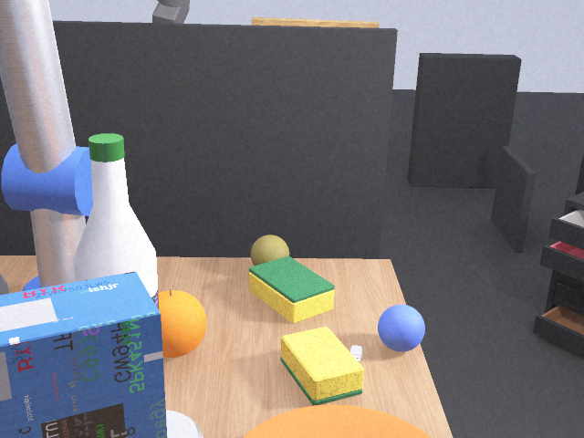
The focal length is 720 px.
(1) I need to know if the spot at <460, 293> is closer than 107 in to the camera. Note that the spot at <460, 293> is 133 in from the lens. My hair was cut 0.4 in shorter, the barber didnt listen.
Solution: no
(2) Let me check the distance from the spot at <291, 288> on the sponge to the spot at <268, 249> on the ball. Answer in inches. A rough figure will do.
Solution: 5 in
